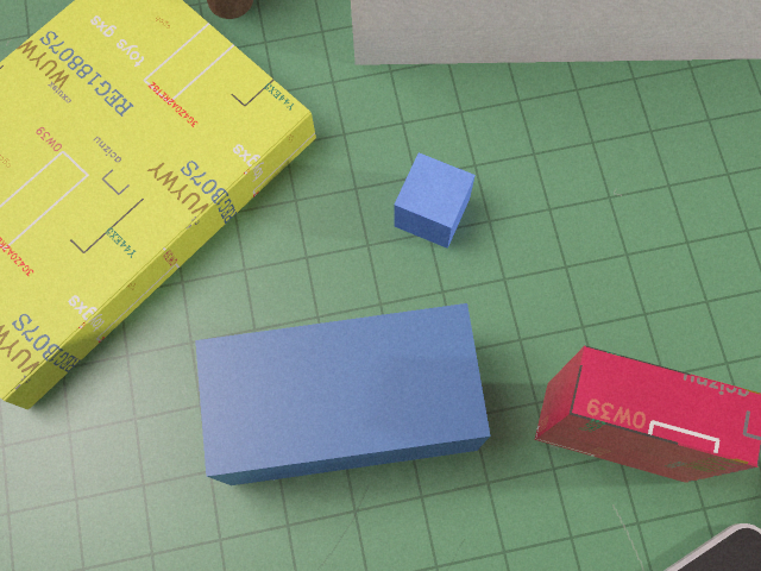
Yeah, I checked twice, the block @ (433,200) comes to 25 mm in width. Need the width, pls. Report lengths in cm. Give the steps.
Actual size = 2.5 cm (given)
No estimate is needed, so the answer is 2.5 cm.
